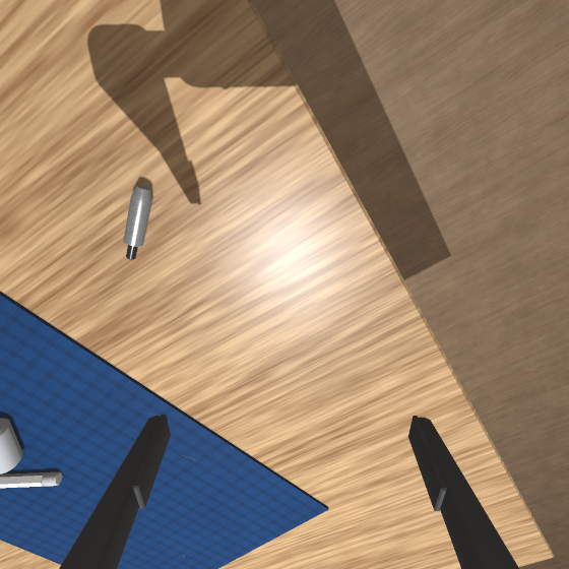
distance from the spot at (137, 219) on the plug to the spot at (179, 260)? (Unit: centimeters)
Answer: 3.5 cm.
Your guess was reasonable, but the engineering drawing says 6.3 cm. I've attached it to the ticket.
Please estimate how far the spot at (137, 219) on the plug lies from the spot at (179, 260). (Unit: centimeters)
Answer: 6.3 cm.
